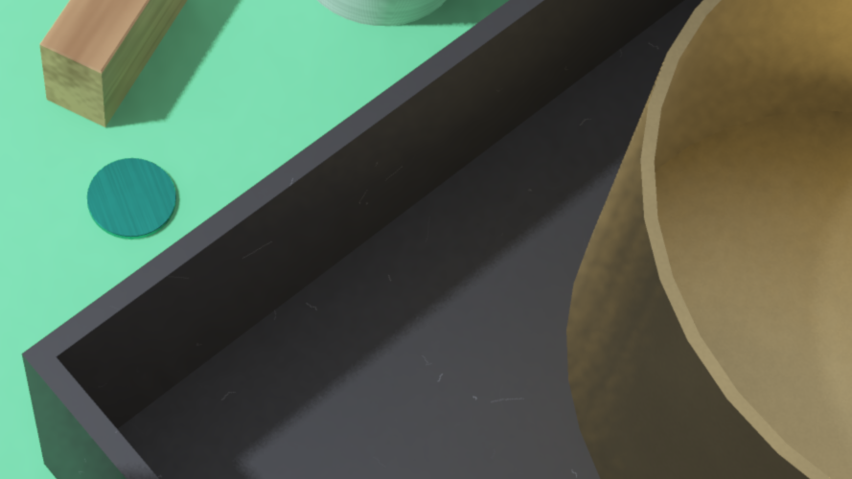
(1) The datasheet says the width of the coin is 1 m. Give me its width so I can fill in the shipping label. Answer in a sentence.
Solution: About 1 inch, going by the photo. Is 1 m a typo?
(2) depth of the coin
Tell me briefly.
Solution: Roughly 19.3 inches from the viewpoint.
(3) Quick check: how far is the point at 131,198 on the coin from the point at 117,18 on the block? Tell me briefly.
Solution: About 2 inches.
